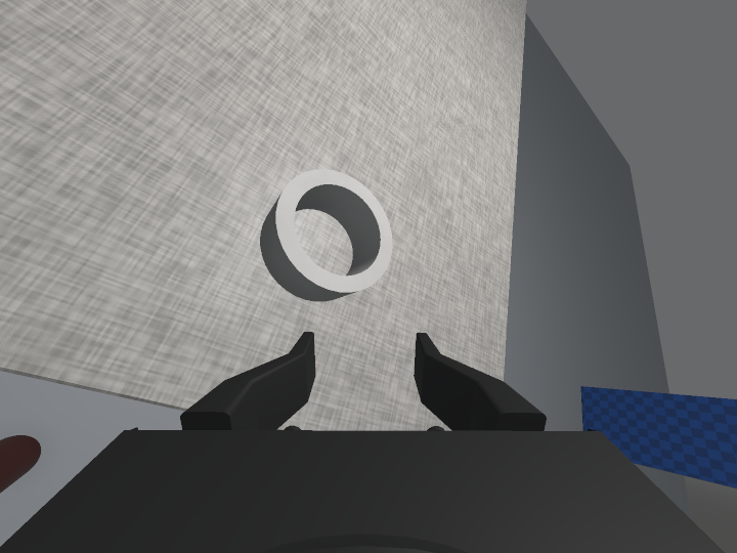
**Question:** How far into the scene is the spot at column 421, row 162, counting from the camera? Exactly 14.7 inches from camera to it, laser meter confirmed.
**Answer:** 14.7 inches

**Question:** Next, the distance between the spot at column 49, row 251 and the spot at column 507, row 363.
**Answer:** approximately 72.6 inches

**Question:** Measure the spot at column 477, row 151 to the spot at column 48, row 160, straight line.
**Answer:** approximately 19.5 inches

